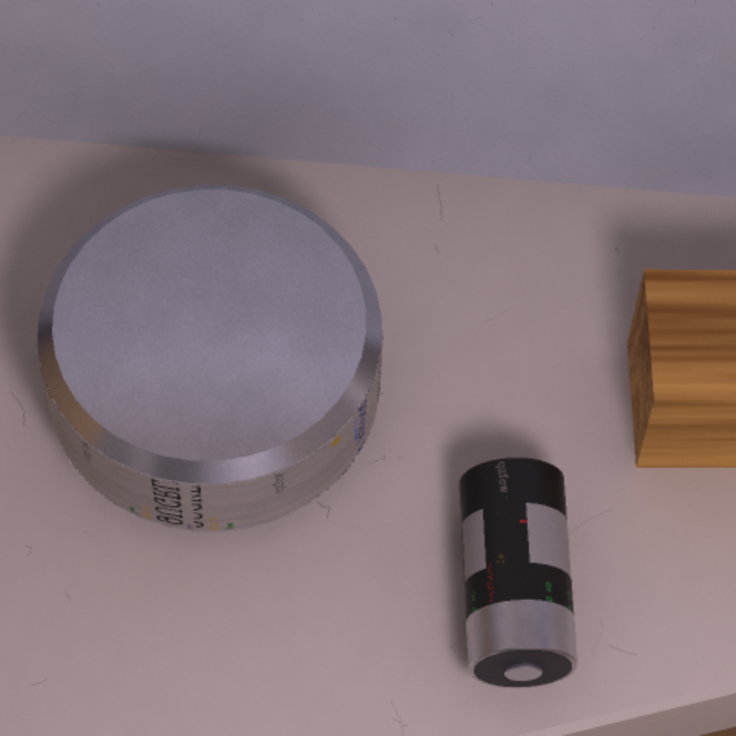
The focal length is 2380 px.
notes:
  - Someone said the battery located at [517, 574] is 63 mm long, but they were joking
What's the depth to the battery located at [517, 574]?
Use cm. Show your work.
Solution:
True span ≈ 5.5 cm
Edge pixels: (512, 457), (523, 687)
Span in the image = √((523 − 512)² + (687 − 457)²) = 230 px
Depth = focal length × true span / span in the image = 2380 × 5.5 / 230 = 56.9 cm
